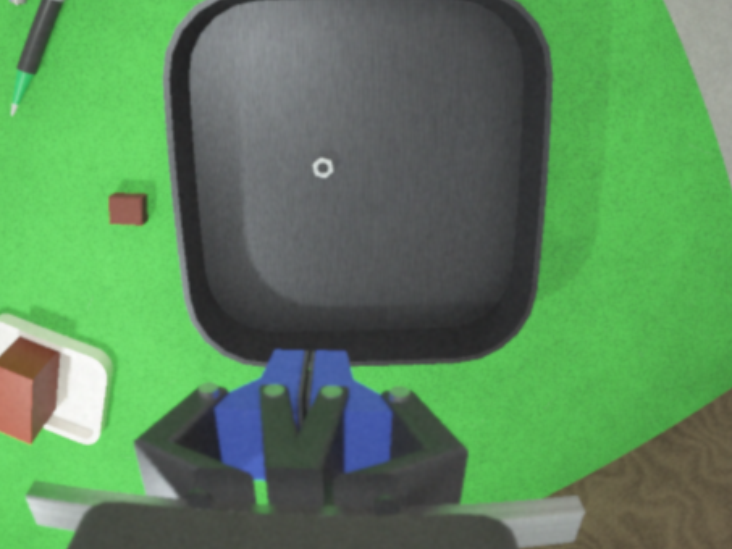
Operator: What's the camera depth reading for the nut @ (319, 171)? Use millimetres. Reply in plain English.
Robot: The depth of the nut @ (319, 171) is 395 mm.
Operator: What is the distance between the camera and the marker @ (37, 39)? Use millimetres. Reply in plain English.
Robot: The depth at the marker @ (37, 39) is 340 mm.
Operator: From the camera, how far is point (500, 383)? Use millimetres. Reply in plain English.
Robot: The range from the camera to point (500, 383) is 475 mm.
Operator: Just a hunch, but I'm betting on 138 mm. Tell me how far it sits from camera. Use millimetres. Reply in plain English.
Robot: The depth of point (500, 383) is 475 mm.
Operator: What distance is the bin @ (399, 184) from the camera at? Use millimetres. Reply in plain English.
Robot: The bin @ (399, 184) is at a depth of 406 mm.
